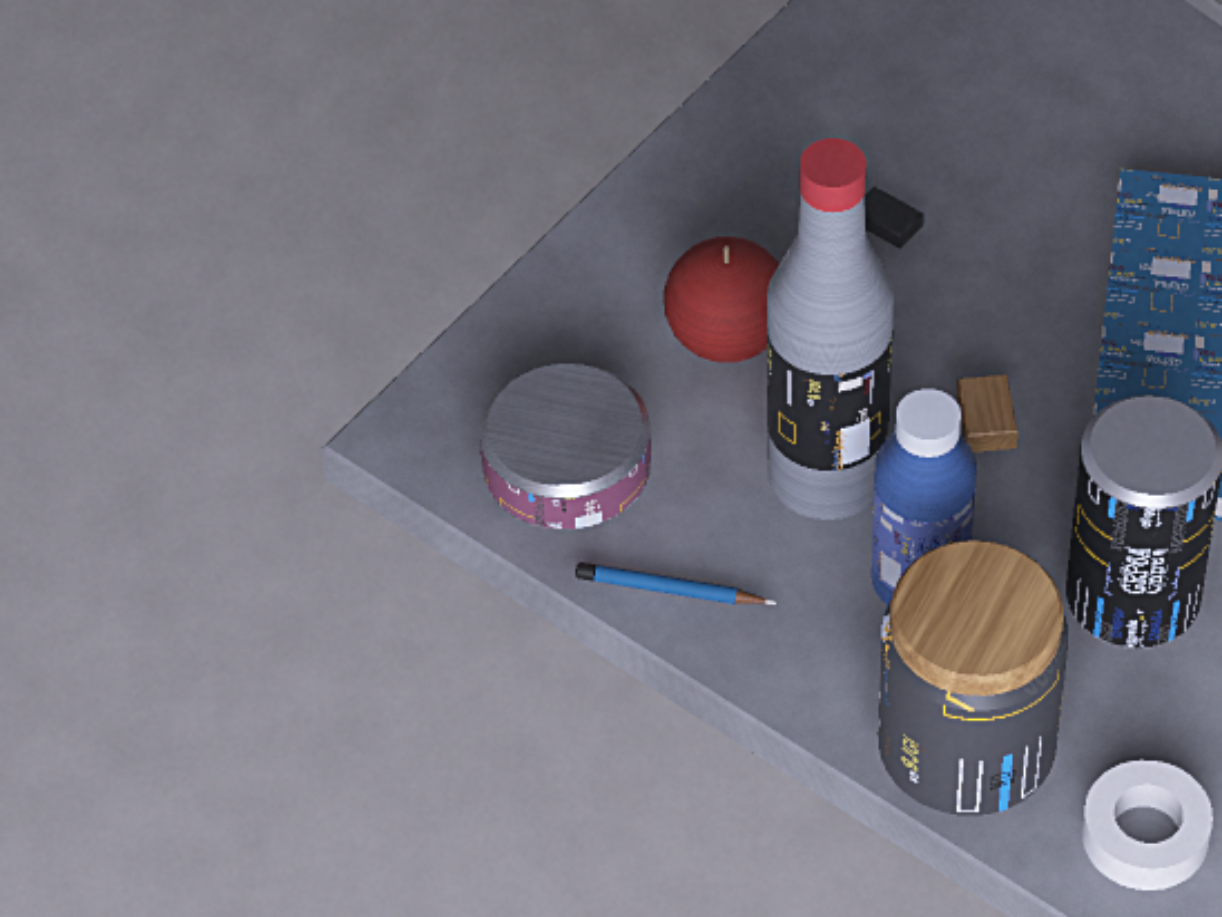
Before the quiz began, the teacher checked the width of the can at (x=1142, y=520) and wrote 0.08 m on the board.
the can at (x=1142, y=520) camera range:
2.11 m
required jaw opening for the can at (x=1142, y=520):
0.08 m
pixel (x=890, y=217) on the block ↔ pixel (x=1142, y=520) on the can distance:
0.38 m
